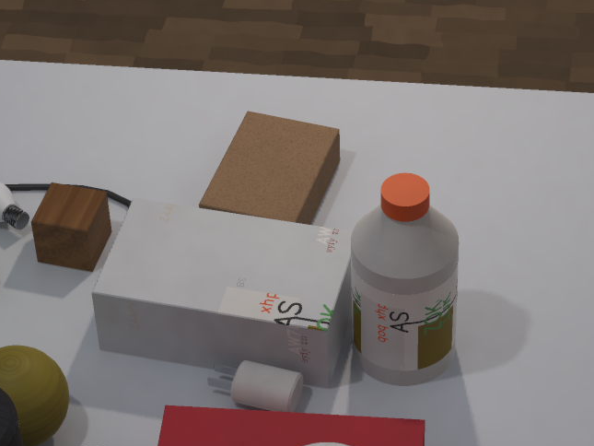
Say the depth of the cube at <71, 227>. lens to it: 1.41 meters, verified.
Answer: 1.41 meters.
